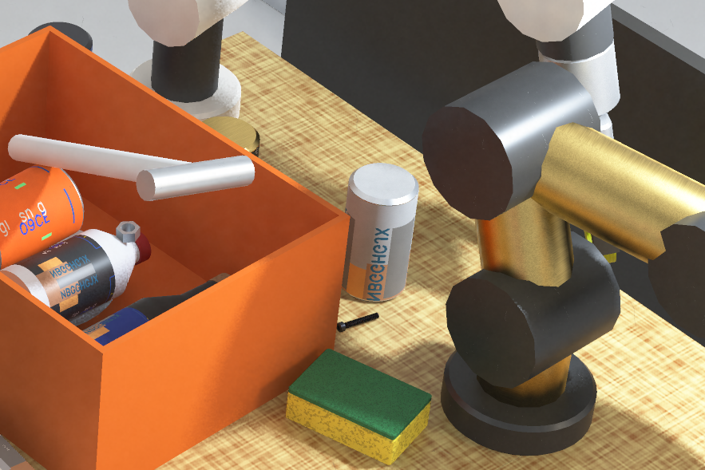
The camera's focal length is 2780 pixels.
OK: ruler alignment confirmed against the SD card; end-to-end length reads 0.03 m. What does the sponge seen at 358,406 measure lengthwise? It comes to about 0.12 m.
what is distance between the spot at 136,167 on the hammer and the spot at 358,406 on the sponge My estimate is 0.29 m.
